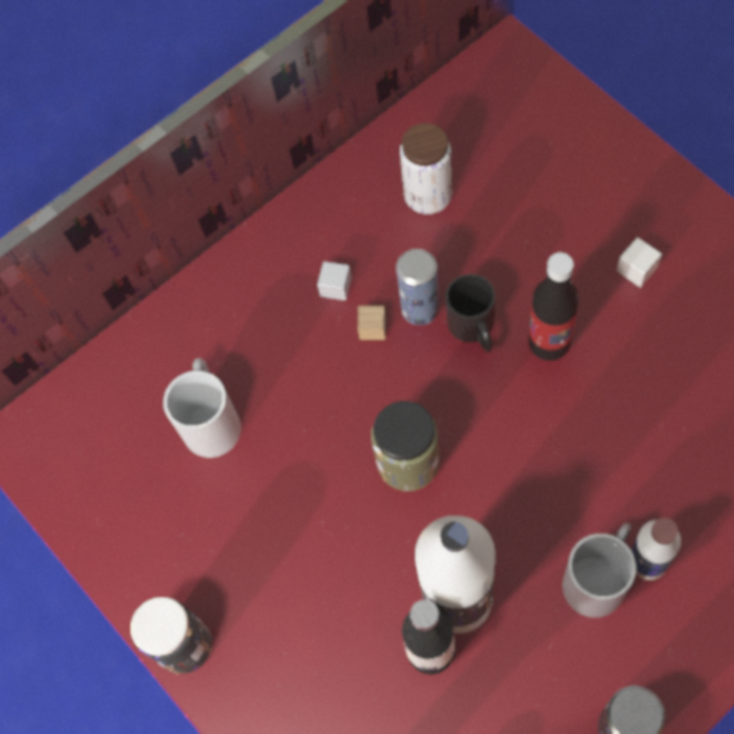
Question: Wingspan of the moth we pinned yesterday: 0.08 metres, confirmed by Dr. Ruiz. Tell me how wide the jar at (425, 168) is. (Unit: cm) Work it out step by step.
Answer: Distance from the camera ≈ 166.5 cm
Opposite edges: (402, 168), (450, 168)
Size in the image = 450 − 402 = 48 px
Focal length ≈ 1190 px
Real size = distance from the camera × size in the image / focal length = 166.5 × 48 / 1190 = 6.7 cm
